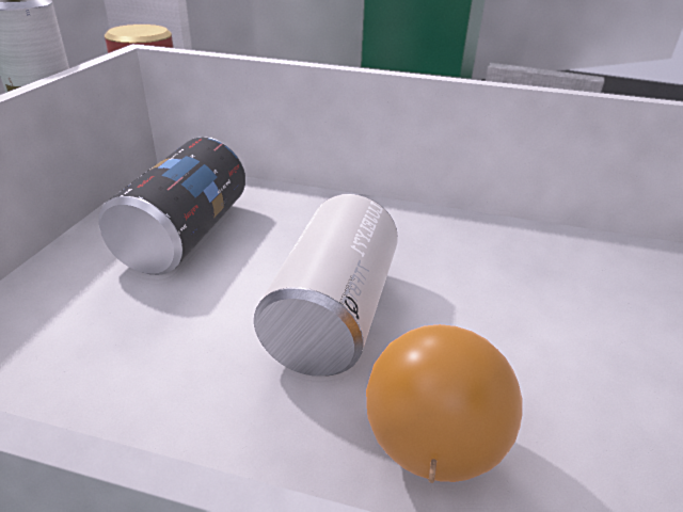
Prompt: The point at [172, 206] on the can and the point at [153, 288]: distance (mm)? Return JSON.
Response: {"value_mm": 63}

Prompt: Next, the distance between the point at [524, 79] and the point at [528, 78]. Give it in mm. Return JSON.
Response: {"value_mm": 18}

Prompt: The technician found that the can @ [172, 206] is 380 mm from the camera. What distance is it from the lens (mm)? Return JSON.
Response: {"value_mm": 380}

